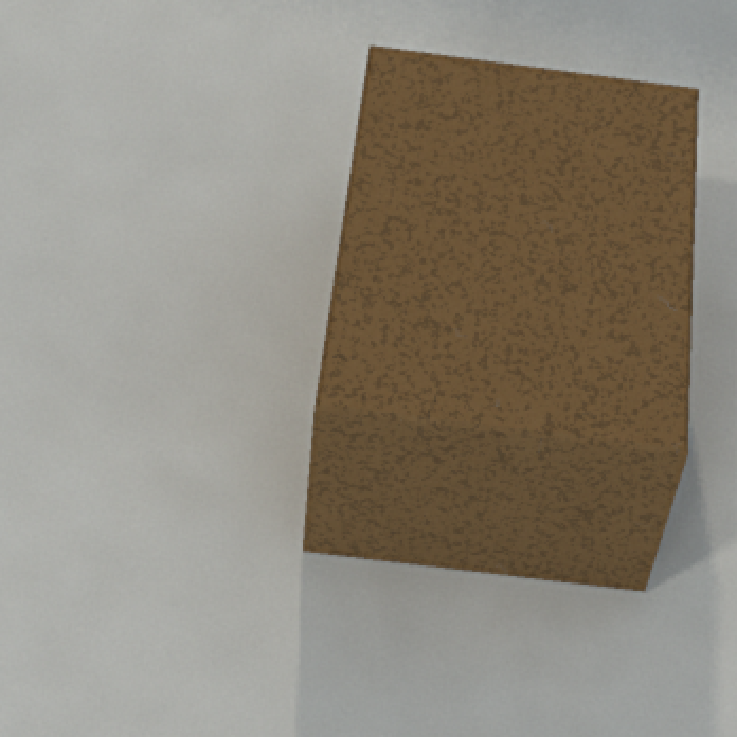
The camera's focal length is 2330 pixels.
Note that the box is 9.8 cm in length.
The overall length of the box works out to 9.8 cm.
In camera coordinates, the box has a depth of 41.8 cm.
